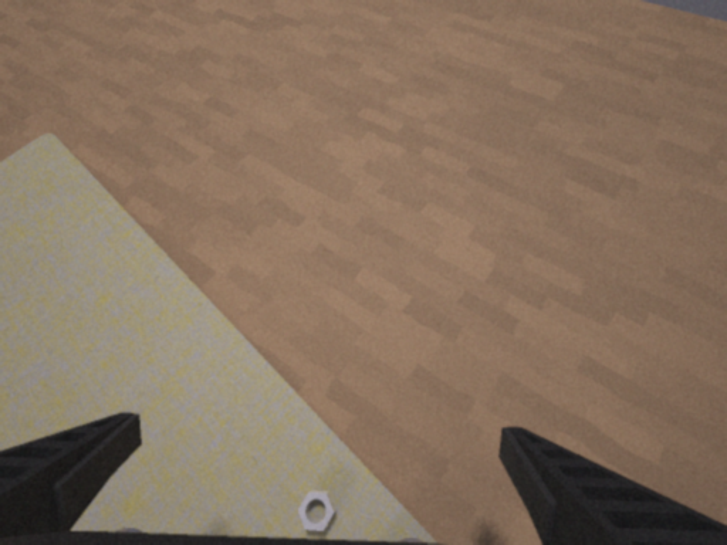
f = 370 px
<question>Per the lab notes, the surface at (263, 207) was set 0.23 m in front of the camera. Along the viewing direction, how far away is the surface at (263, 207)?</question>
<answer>0.23 m</answer>
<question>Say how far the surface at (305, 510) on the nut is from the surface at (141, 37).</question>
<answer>0.386 m</answer>
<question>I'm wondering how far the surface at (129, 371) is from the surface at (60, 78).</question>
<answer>0.274 m</answer>
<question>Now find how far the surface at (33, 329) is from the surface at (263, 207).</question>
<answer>0.145 m</answer>
